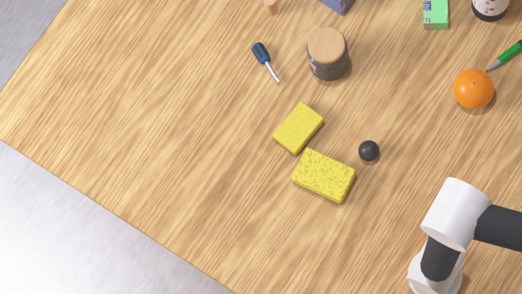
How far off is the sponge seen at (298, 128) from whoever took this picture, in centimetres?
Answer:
312
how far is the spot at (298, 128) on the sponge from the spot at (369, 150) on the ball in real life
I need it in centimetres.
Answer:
15
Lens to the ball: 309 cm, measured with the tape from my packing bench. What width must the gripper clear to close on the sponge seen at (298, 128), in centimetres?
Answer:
6
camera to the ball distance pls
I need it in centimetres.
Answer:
309
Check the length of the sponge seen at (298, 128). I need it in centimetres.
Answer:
9
